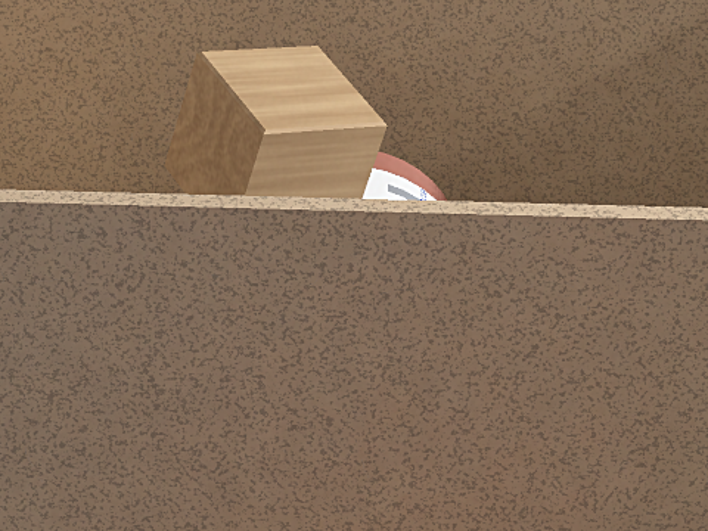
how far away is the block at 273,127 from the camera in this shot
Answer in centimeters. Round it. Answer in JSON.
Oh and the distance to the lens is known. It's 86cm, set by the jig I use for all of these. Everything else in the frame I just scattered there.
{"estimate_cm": 86}
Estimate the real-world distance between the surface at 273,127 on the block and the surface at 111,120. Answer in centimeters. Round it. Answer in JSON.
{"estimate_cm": 20}
